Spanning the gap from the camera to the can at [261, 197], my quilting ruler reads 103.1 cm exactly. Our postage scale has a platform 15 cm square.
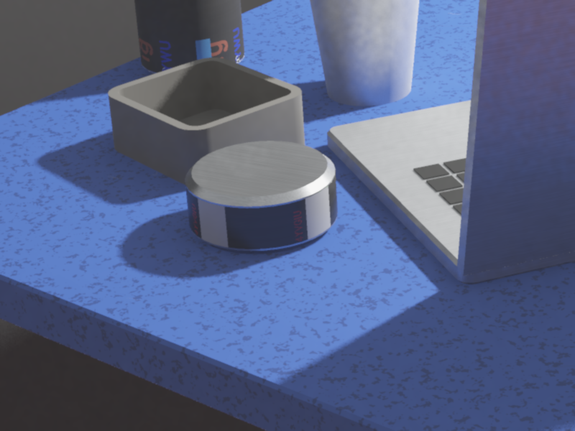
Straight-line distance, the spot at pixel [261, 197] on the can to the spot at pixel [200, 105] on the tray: 23.5 cm.
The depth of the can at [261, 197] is 103.1 cm.
